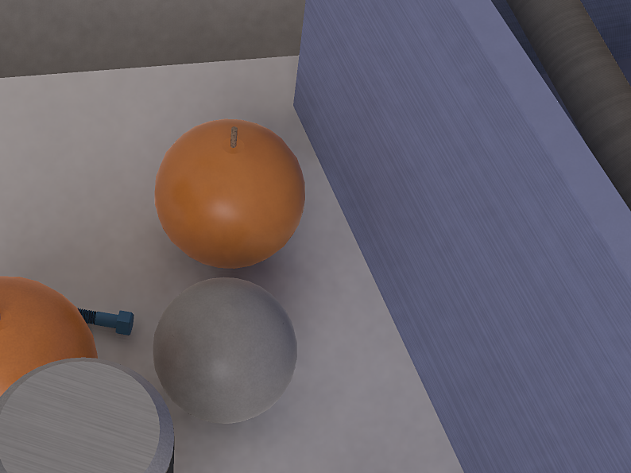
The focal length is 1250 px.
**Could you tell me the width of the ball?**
About 2.2 in.

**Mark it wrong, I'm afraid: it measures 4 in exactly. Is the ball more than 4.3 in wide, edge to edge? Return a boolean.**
false

